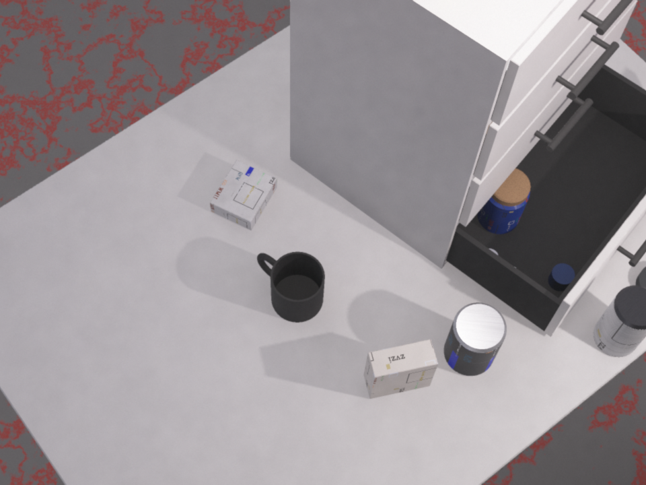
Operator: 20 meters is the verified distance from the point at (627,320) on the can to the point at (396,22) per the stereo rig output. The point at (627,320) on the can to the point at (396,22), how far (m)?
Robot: That 20 meters doesn't fit this picture. I'd estimate 0.55 meters.
